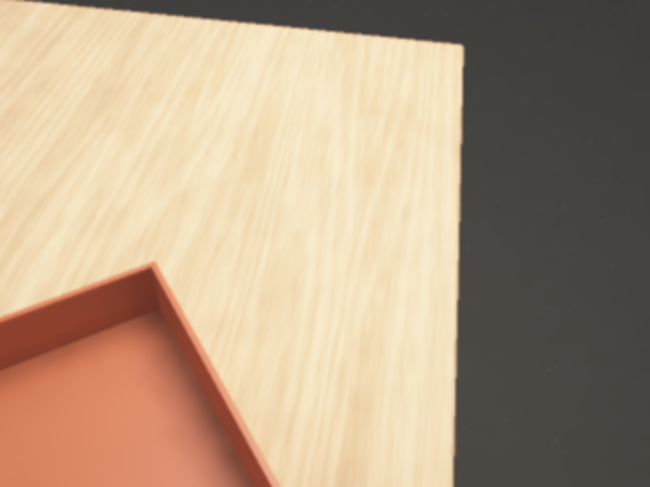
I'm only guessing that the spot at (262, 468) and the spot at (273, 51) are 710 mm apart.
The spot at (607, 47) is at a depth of 2153 mm.
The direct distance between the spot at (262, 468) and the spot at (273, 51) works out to 452 mm.
